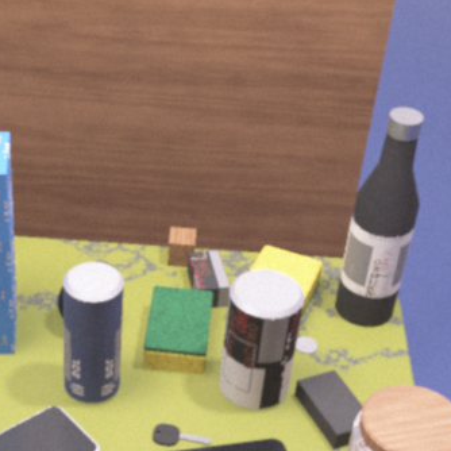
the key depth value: 102 centimeters
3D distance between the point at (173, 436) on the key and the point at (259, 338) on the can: 12.1 centimeters
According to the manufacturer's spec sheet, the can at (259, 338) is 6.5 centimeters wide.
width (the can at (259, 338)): 6.5 centimeters
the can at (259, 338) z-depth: 99.3 centimeters
